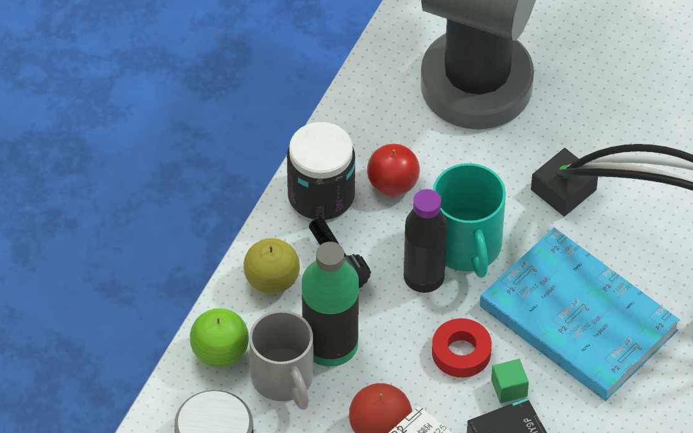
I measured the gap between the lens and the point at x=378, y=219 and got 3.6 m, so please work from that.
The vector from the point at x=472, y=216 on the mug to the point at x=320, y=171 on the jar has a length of 0.19 m.
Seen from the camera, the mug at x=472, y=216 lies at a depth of 3.6 m.
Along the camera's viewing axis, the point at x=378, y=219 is 3.6 m out.
